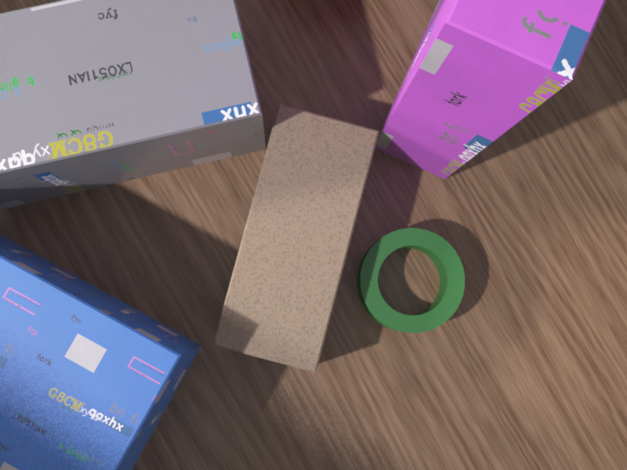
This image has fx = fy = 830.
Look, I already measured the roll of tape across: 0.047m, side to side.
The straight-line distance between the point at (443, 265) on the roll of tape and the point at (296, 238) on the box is 0.069m.
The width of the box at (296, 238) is 0.043m.
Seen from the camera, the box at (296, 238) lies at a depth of 0.341m.
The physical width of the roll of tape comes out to 0.047m.
